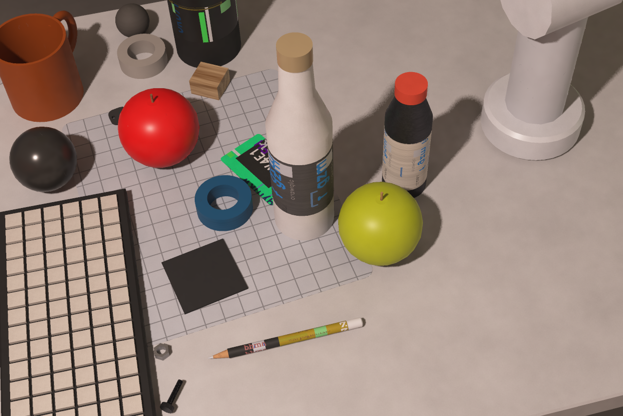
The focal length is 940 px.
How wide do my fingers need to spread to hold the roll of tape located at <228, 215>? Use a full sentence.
The true width of the roll of tape located at <228, 215> is 0.056 m.

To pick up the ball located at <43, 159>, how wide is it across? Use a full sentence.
The true width of the ball located at <43, 159> is 0.065 m.

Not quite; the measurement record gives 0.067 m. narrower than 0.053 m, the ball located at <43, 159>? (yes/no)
No.

